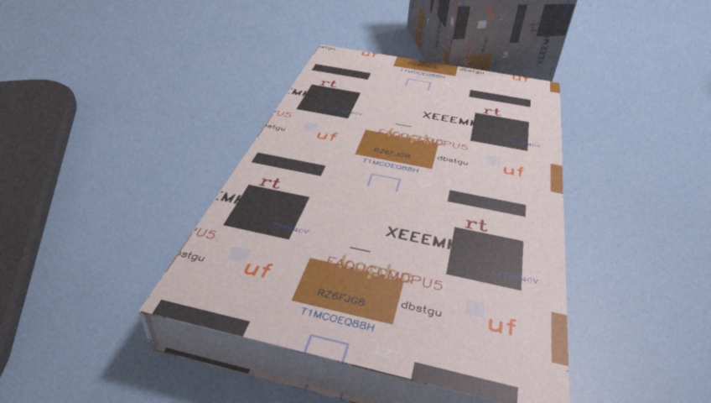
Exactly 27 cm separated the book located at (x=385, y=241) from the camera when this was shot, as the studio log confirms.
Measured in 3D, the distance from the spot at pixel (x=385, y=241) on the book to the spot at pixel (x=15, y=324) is 17.1 cm.
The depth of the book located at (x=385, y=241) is 27 cm.
